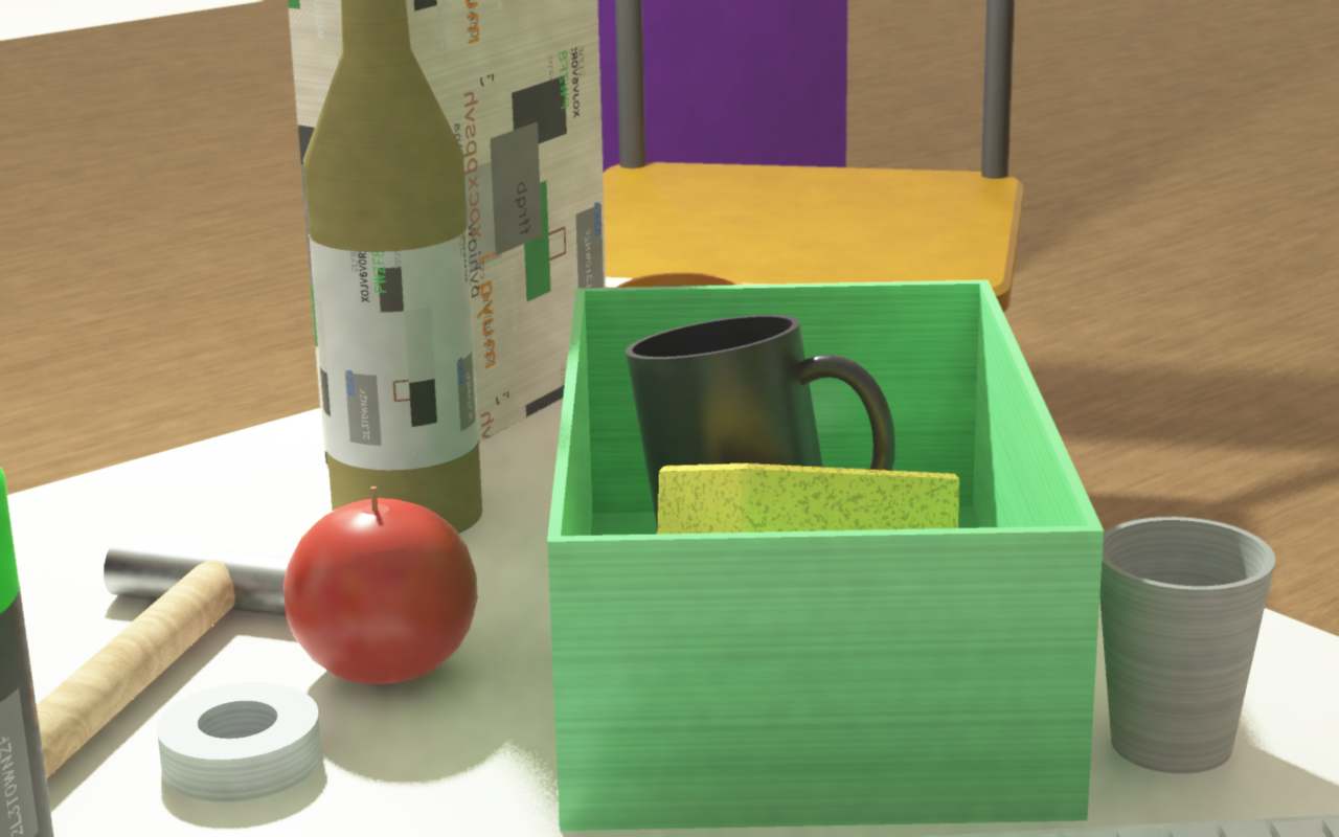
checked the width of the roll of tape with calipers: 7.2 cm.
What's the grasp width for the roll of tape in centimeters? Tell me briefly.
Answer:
7.2 cm
